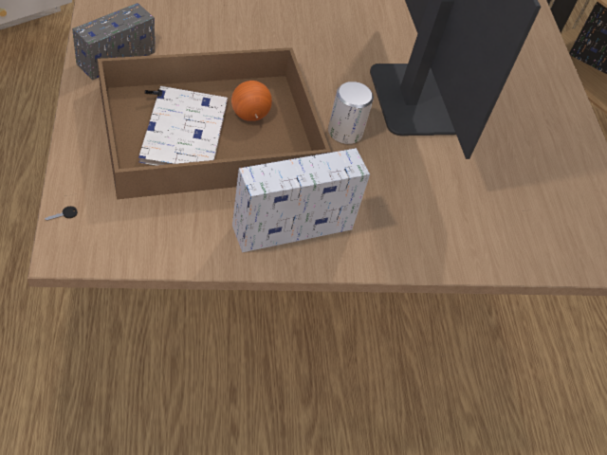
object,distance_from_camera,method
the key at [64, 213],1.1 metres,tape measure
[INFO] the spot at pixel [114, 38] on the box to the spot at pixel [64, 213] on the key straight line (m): 0.32
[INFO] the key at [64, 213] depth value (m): 1.1
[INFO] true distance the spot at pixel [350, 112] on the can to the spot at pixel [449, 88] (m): 0.16
